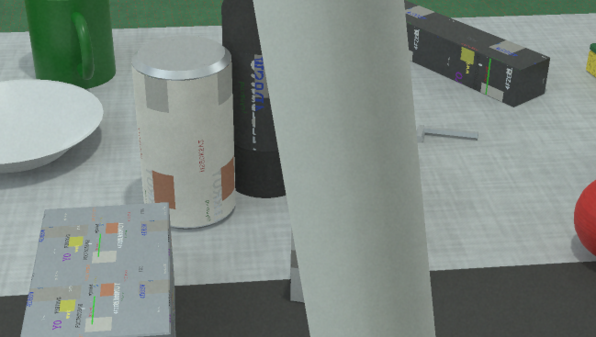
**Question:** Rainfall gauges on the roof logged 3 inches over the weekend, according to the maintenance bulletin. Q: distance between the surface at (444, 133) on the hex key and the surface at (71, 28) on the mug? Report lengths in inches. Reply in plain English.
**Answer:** A straight line from the surface at (444, 133) on the hex key to the surface at (71, 28) on the mug would be 13 inches long.

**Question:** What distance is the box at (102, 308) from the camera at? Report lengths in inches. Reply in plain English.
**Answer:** Seen from the camera, the box at (102, 308) lies at a depth of 19 inches.

